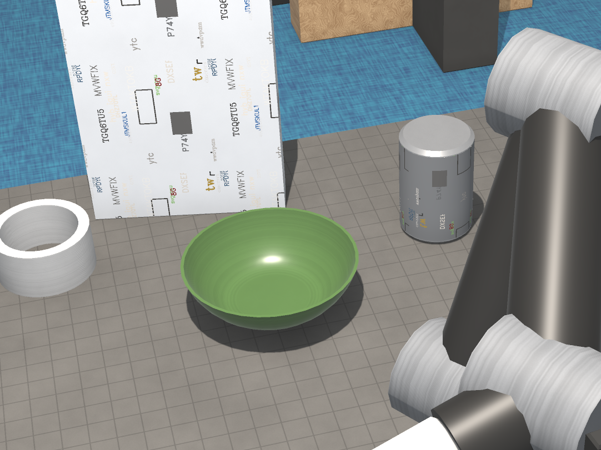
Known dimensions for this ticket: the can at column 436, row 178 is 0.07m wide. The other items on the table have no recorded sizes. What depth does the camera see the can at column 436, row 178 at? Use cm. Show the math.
True size = 7.0 cm (your figure)
Opposite edges: (399, 178), (472, 178)
Size in pixels = 472 - 399 = 73 px
Focal length ~ 1320 px
Depth = focal length * true size / size in pixels = 1320 * 7.0 / 73 = 126.6 cm
